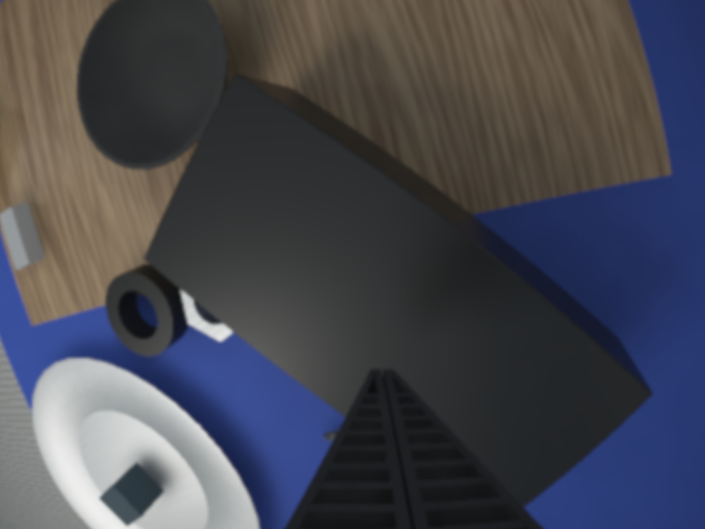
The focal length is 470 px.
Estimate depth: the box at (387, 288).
Roughly 6.9 inches.
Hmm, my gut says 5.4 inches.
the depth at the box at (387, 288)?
The box at (387, 288) sits about 6.9 inches away.
